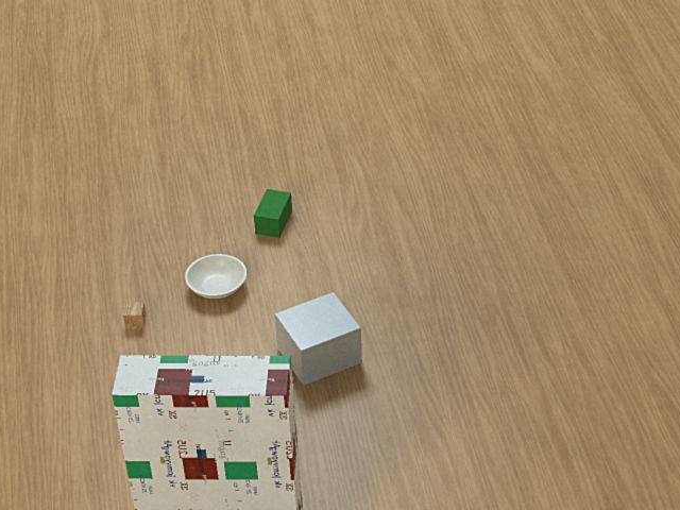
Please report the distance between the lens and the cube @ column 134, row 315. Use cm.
Roughly 195cm

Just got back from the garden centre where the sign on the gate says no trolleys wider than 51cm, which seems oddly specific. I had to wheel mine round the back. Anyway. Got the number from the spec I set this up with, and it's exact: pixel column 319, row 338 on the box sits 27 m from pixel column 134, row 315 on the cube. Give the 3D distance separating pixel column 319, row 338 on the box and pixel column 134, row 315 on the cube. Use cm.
It looks closer to 27cm, so I'd double-check that 27 m.

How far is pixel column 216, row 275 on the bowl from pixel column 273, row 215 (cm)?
Roughly 13cm

